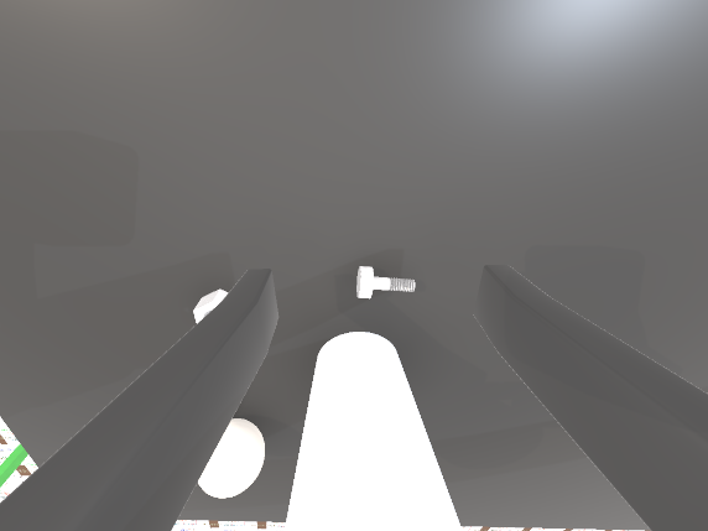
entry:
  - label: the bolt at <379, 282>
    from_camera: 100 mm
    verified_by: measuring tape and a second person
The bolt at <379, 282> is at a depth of 100 mm.
